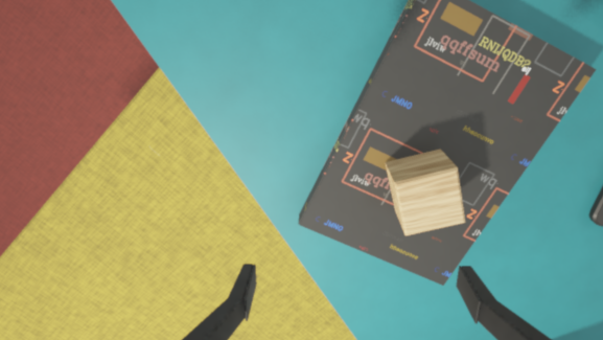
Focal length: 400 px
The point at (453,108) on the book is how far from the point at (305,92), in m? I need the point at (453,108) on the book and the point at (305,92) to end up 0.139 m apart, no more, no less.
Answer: About 0.103 m
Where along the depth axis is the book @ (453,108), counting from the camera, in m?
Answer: About 0.273 m
